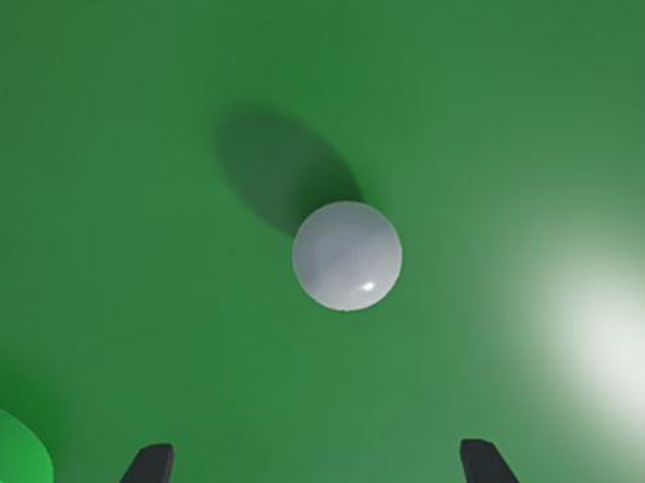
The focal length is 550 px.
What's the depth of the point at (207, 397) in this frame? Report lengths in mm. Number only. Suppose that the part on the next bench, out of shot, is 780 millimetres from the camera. 219
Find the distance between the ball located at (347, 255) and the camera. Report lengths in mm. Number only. 150
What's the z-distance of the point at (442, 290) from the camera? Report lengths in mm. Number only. 196
